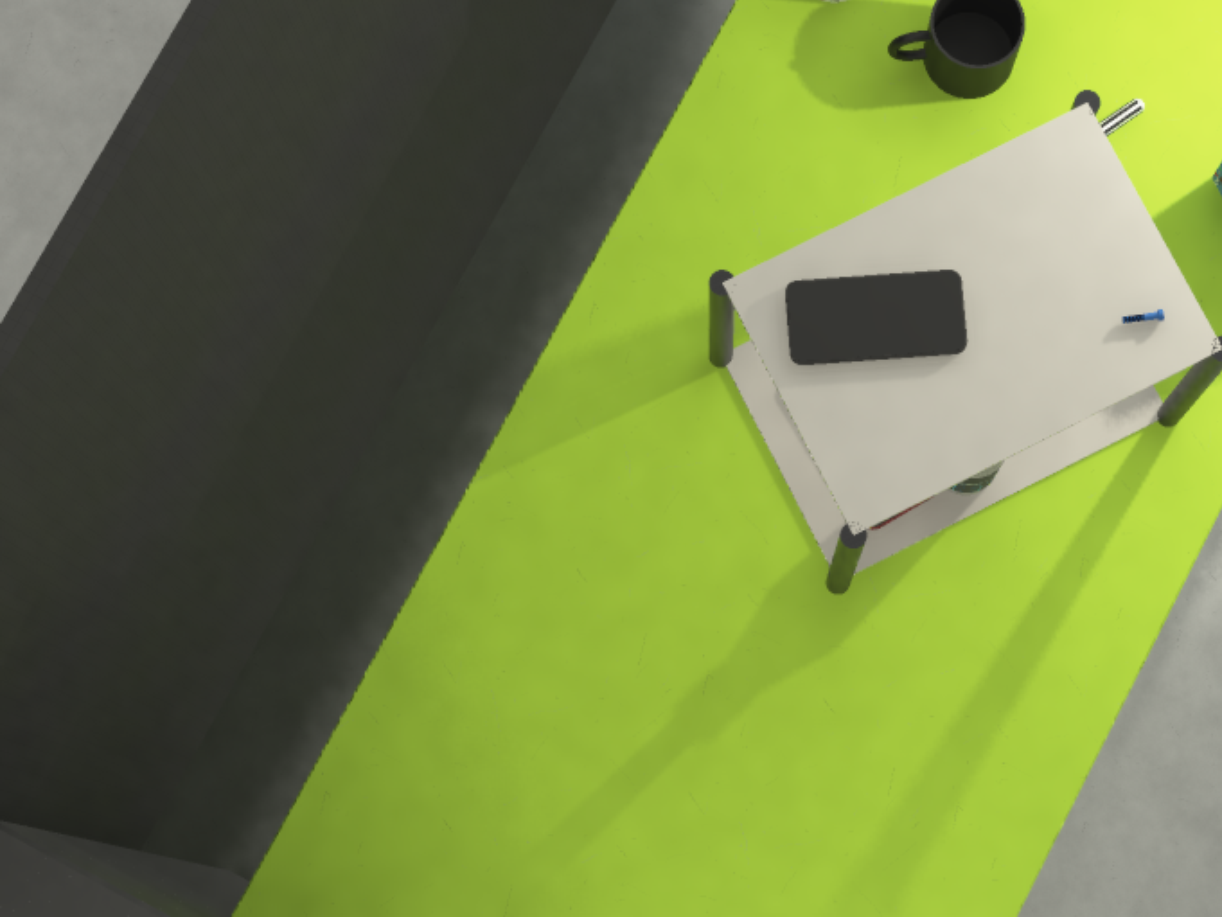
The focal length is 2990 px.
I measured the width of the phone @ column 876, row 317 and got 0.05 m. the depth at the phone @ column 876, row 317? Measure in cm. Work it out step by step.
True span ≈ 5.0 cm (from the question)
Endpoints: (873, 276), (879, 359)
Apparent span = √((879 − 873)² + (359 − 276)²) = 83 px
Distance = focal length × true span ÷ apparent span = 2990 × 5.0 ÷ 83 = 180.1 cm
